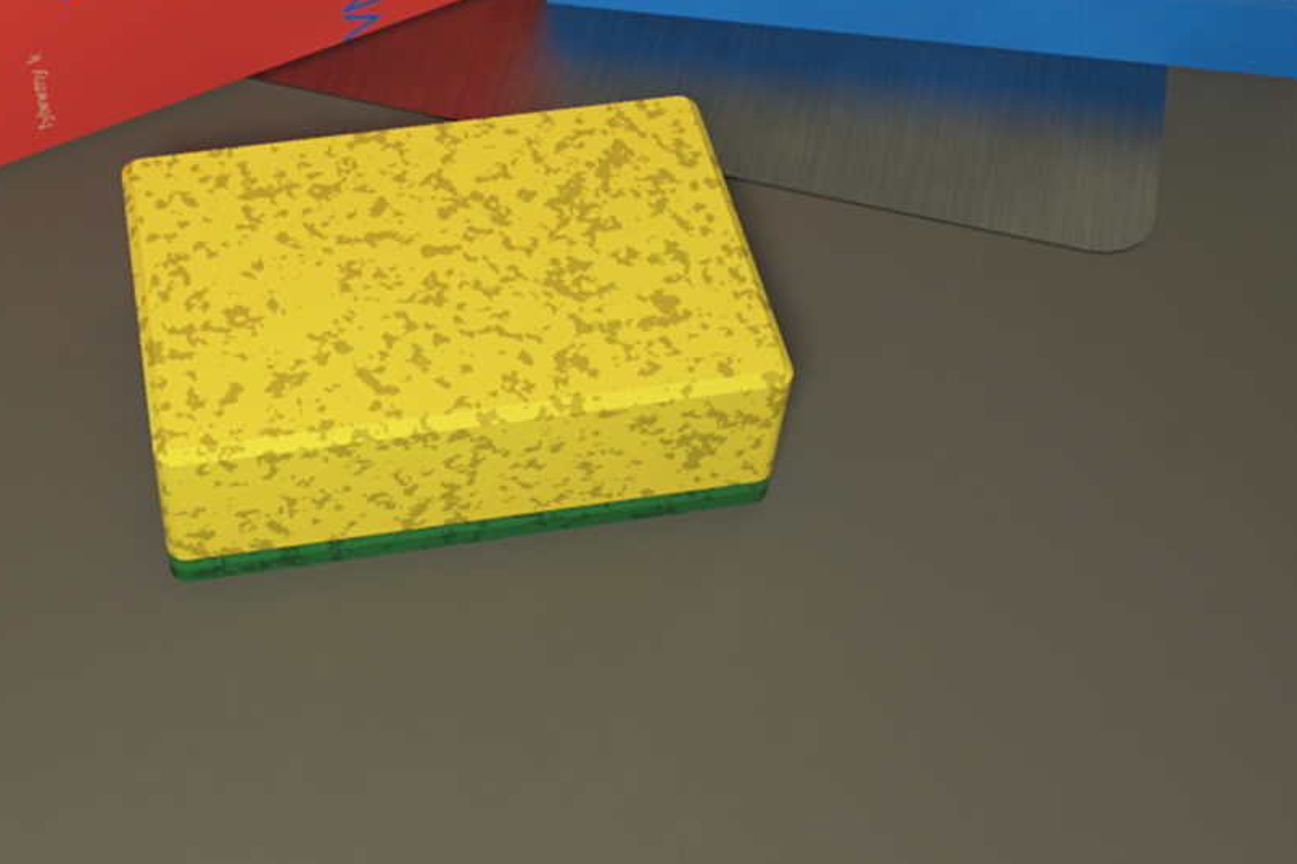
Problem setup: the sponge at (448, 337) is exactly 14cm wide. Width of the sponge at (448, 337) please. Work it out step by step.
Physical size = 14.0 cm (from the question)
There's nothing to calculate: the width is 14.0 cm.
